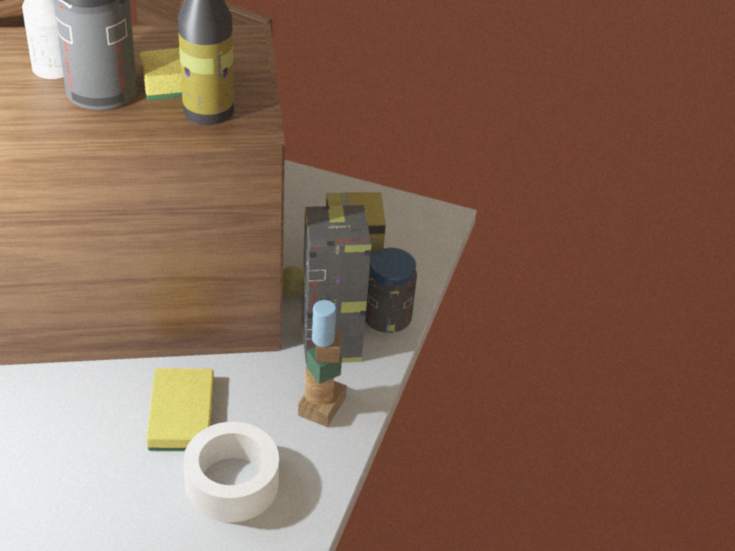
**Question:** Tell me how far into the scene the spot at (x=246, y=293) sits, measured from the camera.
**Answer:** Maybe 1.5 meters.

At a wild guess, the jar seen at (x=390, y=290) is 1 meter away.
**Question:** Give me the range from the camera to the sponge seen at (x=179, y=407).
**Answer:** It's 1.47 meters away.

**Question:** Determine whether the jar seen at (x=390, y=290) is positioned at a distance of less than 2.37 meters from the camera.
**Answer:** yes

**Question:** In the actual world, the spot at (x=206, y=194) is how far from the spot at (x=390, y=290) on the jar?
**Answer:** The distance is about 0.3 meters.

